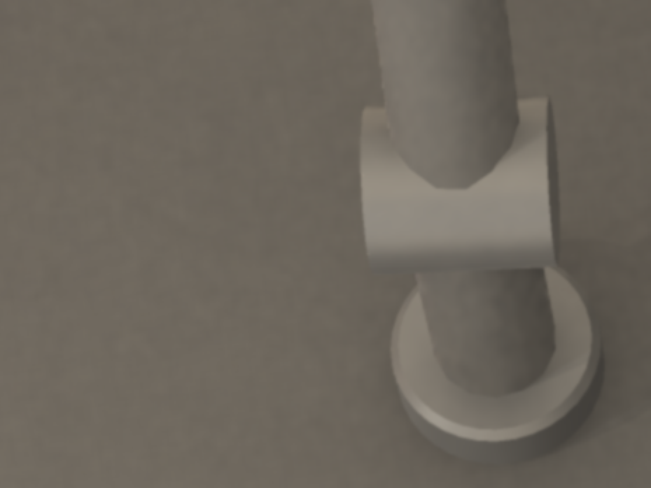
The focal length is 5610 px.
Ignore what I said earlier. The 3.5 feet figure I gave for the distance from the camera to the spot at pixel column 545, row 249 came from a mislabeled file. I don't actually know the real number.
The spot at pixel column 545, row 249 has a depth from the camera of 8 feet.
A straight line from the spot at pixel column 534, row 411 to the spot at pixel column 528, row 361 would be 0.1 feet long.
